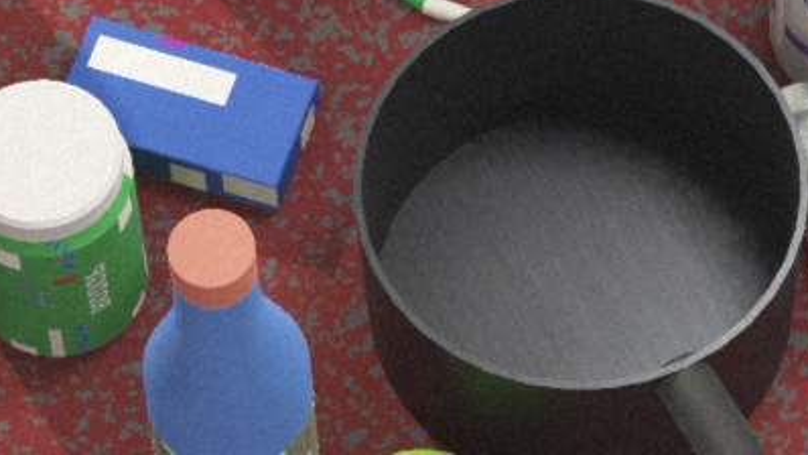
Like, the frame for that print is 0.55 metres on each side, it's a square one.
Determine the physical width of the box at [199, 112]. About 0.05 metres.
